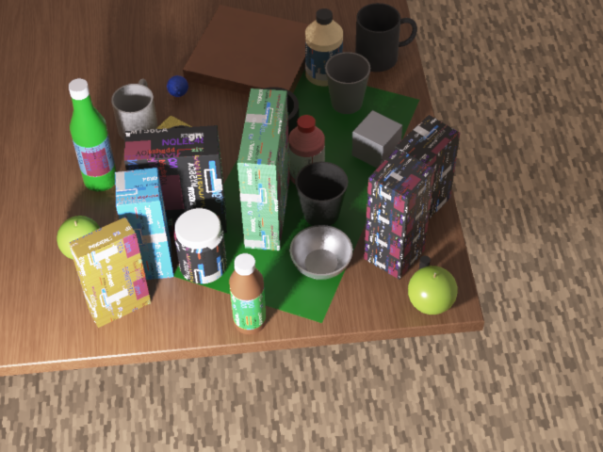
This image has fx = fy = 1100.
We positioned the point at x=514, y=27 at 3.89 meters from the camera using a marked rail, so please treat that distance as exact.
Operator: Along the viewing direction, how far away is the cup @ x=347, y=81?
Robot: 2.44 meters from the camera.
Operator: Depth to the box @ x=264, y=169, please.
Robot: Depth: 2 meters.
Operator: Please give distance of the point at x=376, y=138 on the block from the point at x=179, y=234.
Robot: I get 0.48 meters.
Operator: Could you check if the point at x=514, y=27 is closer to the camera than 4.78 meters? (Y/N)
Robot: Y
